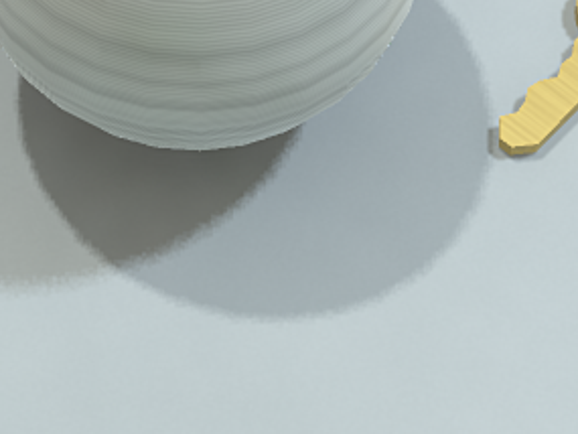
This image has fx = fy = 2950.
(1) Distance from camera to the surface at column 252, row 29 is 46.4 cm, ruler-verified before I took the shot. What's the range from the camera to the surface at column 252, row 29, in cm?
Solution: 46.4 cm.
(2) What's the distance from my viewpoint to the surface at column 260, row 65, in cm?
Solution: 46.9 cm.
